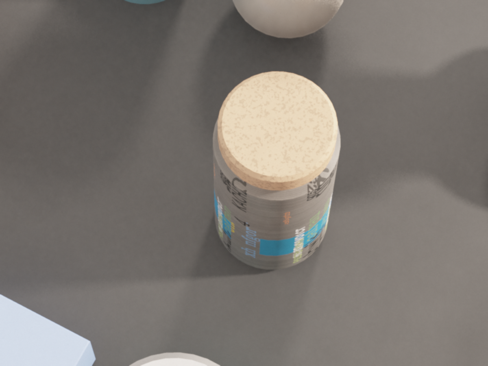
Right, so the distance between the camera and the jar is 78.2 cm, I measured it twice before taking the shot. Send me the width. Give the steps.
Depth = 78.2 cm, as given
Endpoints: (213, 170), (336, 170)
Span in pixels = 336 - 213 = 123 px
Focal length ≈ 1610 px
Physical span = depth * span in pixels / focal length = 78.2 * 123 / 1610 = 6.0 cm
